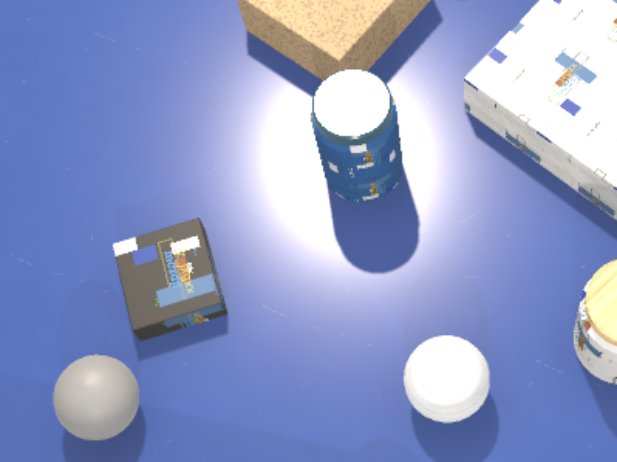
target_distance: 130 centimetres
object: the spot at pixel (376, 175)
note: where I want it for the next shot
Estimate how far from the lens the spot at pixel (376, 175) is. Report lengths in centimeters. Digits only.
102.5
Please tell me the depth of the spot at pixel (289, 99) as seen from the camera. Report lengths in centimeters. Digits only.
112.2
